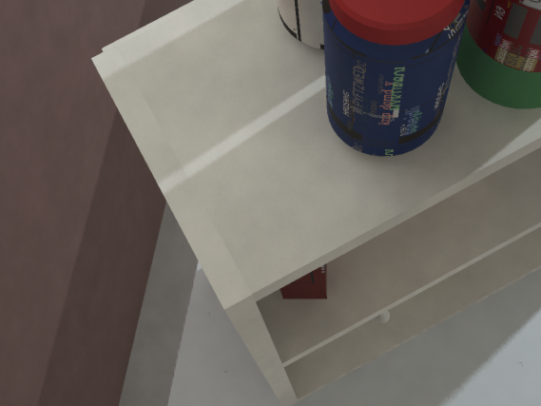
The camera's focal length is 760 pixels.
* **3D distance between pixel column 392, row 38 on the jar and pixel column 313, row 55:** 14.4 cm
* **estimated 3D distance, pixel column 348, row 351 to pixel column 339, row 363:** 1.7 cm
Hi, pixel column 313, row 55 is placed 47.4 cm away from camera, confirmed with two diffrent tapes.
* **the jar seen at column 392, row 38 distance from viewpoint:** 33.5 cm
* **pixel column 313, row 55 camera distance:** 47.4 cm
